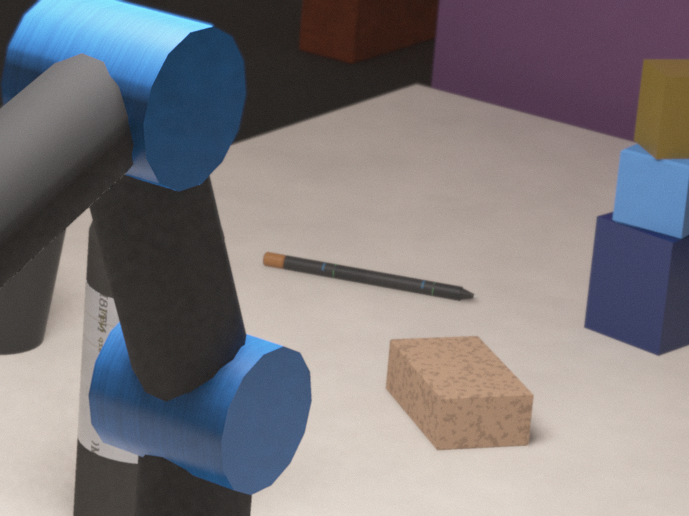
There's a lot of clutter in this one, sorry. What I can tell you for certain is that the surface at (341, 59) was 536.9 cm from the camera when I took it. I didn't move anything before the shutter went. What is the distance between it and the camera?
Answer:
536.9 cm
